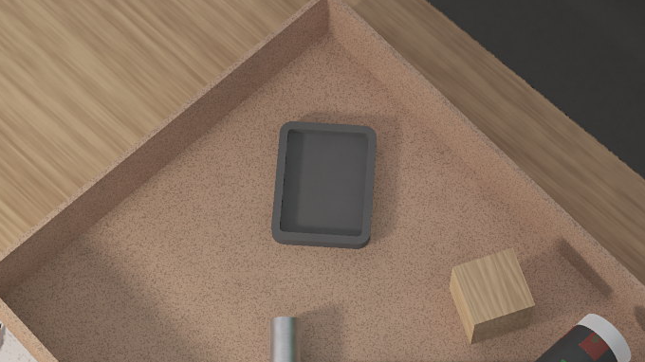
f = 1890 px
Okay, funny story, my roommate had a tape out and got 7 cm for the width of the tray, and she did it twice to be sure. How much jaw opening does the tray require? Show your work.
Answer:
Actual size = 7.0 cm, as given
So the width is 7.0 cm.
